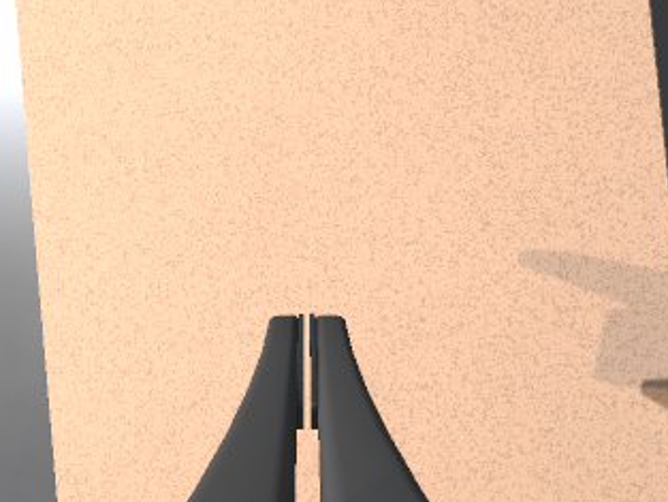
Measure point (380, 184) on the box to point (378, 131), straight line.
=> 1.6 cm.
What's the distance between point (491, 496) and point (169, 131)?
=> 14.5 cm.
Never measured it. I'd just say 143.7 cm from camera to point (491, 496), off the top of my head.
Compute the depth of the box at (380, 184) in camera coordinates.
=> 19.1 cm.
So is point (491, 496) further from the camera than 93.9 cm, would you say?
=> No.
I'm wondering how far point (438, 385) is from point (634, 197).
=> 7.7 cm.
